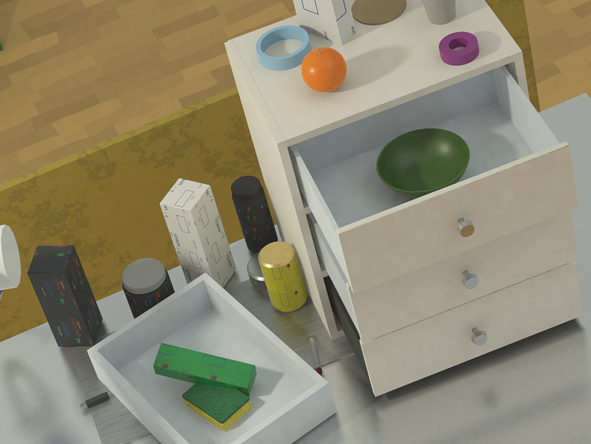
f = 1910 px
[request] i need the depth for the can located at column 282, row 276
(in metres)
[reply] roughly 3.38 metres
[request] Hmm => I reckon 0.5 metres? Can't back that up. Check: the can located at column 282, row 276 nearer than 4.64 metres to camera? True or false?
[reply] true
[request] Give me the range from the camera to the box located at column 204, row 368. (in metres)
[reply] roughly 3.3 metres
